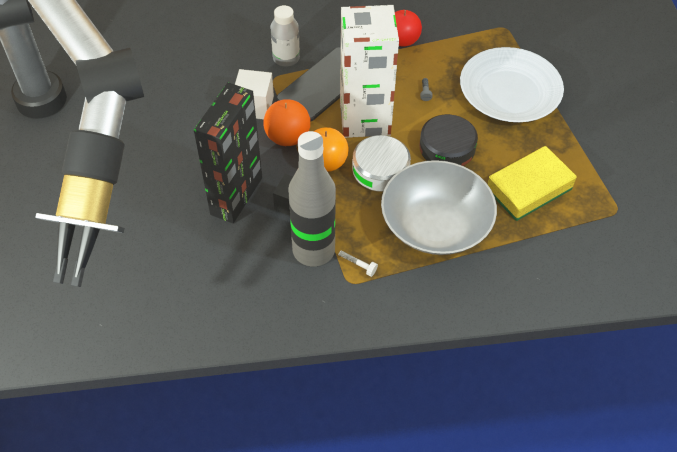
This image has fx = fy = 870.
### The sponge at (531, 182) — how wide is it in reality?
~8 cm

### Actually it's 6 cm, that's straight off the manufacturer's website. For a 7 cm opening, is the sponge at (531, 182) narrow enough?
Yep

